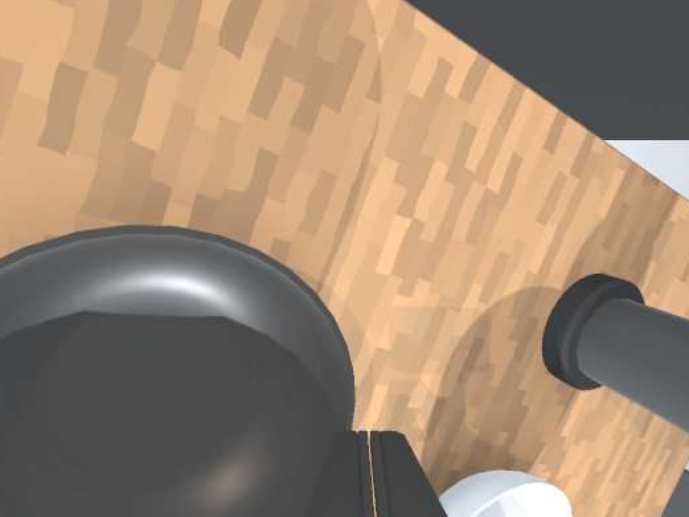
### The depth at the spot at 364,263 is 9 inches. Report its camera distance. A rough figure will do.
9 inches

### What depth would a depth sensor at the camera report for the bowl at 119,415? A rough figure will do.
7 inches

